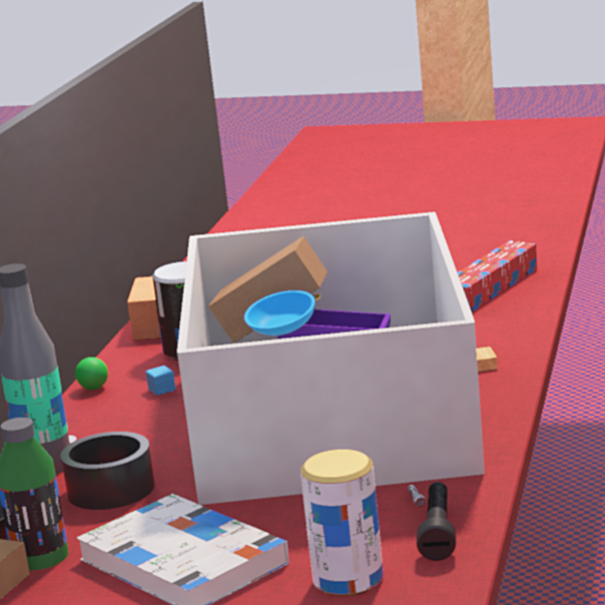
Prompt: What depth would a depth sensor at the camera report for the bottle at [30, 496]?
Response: 1.64 meters

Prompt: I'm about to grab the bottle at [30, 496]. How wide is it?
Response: 0.05 meters

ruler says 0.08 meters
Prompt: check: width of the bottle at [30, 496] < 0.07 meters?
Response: No

